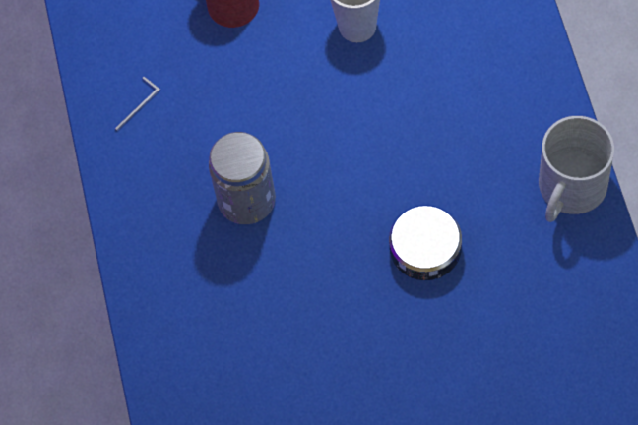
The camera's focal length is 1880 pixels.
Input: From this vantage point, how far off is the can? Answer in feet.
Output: 7.2 ft.
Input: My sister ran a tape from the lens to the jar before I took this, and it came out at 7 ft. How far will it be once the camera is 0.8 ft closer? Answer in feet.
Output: 6.2 ft.
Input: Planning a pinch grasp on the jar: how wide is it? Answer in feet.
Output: 0.2 ft.
